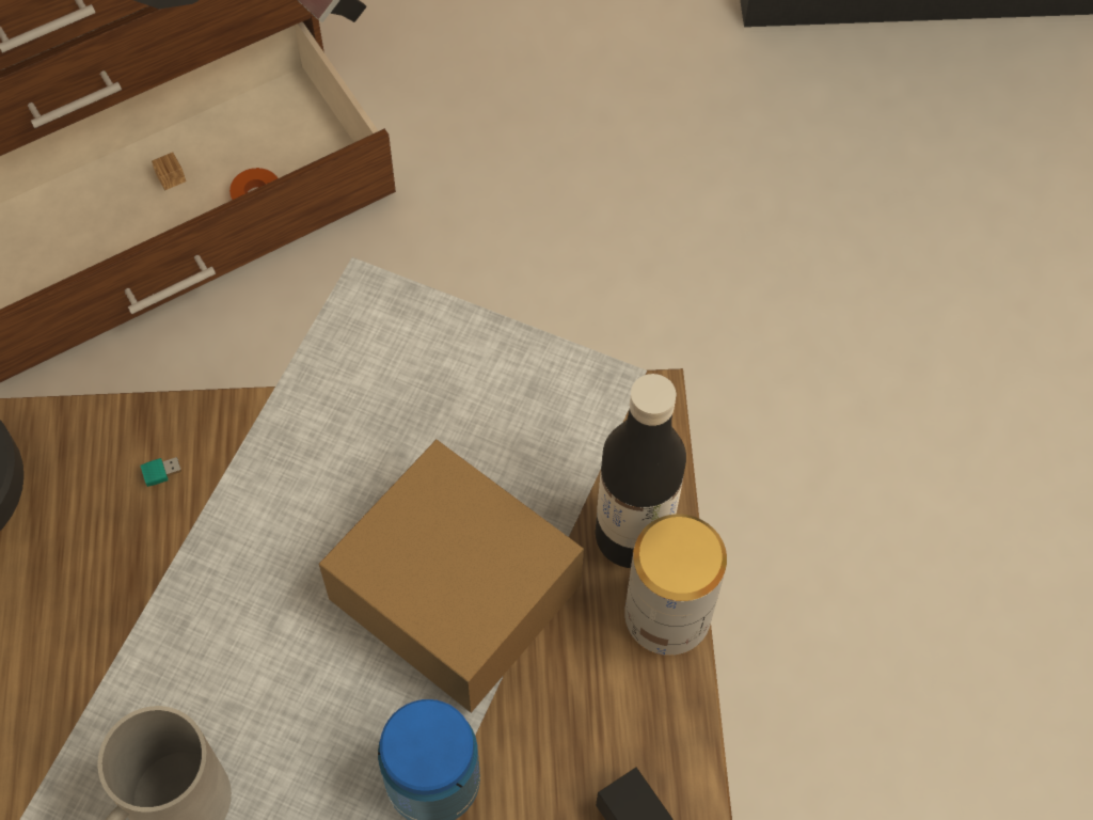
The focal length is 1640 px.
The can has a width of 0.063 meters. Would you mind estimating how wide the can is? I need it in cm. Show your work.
Actual span: about 6.3 cm (given)
Answer: 6.3 cm
